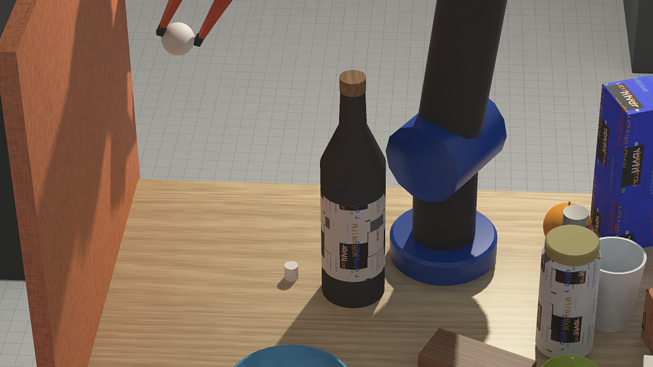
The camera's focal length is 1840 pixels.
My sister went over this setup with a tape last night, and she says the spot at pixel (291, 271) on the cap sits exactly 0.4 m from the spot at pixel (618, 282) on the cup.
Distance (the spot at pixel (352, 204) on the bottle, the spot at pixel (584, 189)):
1.51 m
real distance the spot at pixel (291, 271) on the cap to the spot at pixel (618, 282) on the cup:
0.4 m
